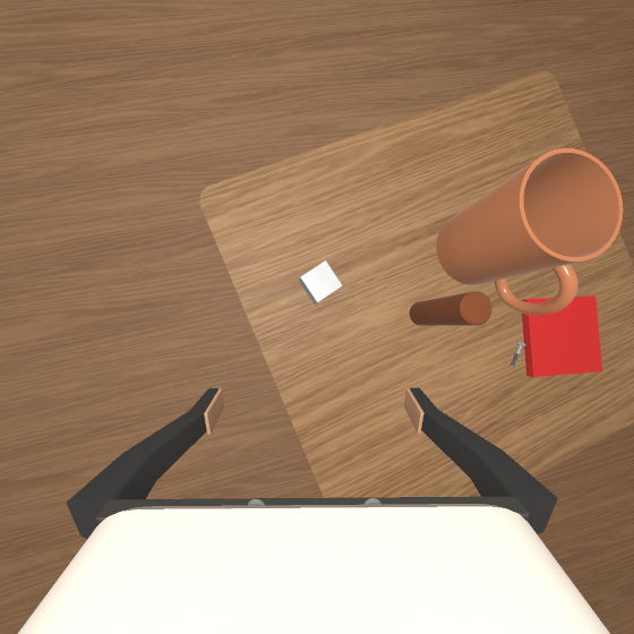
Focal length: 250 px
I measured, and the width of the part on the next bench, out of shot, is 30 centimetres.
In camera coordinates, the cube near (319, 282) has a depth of 22.1 centimetres.
